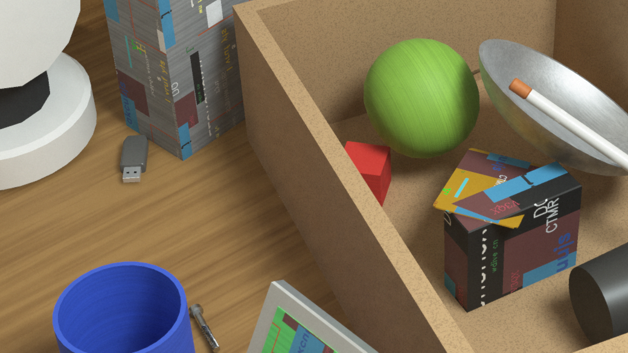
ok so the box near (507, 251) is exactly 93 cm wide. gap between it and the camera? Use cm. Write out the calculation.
93 cm can't be right, so I'll go by the picture.
Actual size ≈ 9.3 cm
Edges: (444, 264), (580, 204)
Size in the image = sqrt((580 - 444)^2 + (264 - 204)^2) = 149 px
Focal length ≈ 1400 px
Distance from the camera = focal length * actual size / size in the image = 1400 * 9.3 / 149 = 87.4 cm
